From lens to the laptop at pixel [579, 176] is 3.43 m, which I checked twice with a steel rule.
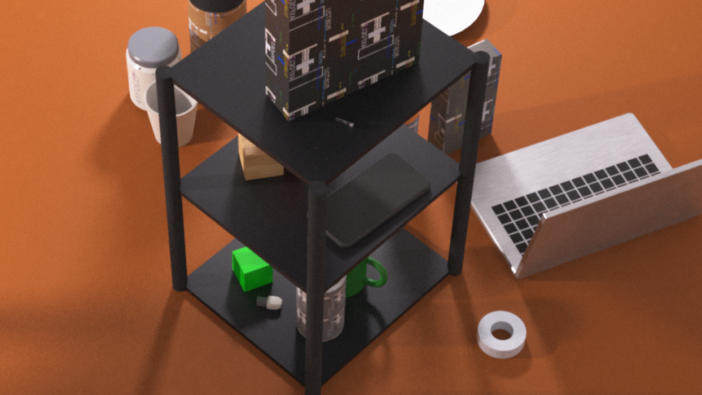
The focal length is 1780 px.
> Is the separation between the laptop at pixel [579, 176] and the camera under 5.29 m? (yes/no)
Yes.
